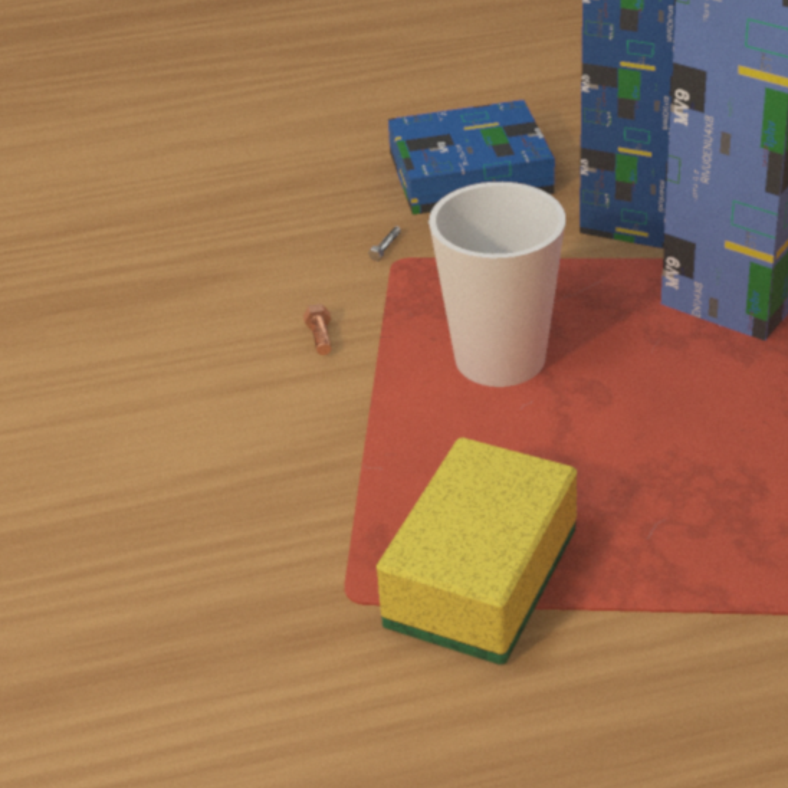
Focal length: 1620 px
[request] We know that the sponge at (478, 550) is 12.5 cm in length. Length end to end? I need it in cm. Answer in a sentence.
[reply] The span of the sponge at (478, 550) along its longest direction is 12.5 cm.
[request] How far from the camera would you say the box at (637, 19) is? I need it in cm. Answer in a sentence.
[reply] The depth of the box at (637, 19) is 112.8 cm.
